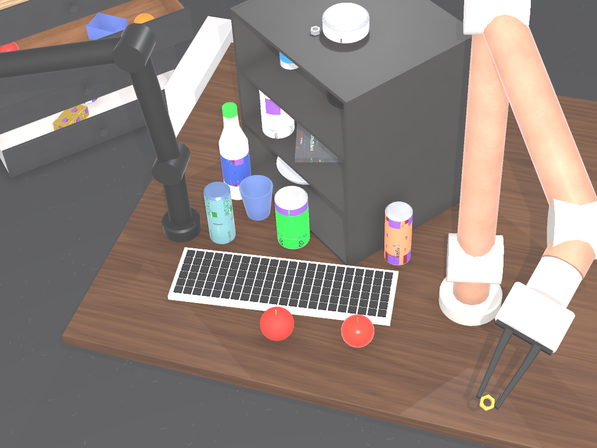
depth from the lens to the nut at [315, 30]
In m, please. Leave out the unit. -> 2.01
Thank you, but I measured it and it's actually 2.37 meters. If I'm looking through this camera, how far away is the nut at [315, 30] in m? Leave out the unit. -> 2.37
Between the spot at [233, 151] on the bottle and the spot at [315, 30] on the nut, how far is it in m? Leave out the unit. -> 0.41
